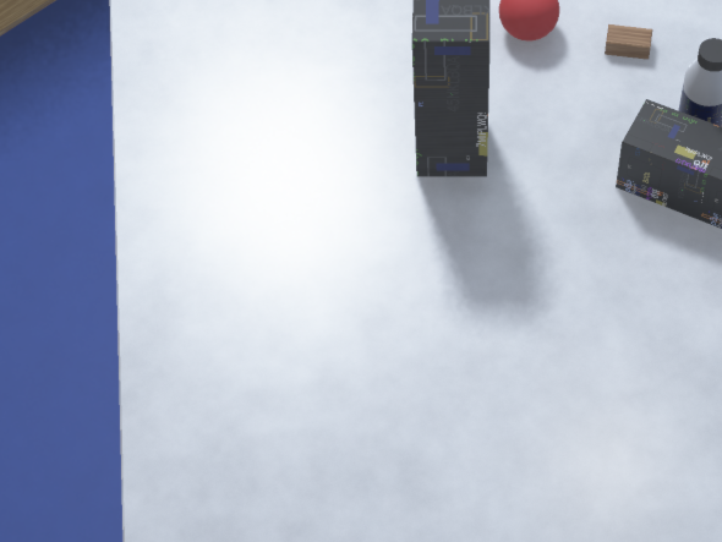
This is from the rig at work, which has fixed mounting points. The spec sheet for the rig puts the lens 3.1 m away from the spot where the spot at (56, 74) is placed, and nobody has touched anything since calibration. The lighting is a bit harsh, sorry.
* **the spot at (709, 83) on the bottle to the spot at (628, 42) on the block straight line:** 0.19 m
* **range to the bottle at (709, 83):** 1.8 m
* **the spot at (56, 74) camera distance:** 3.1 m
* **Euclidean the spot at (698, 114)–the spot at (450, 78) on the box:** 0.3 m
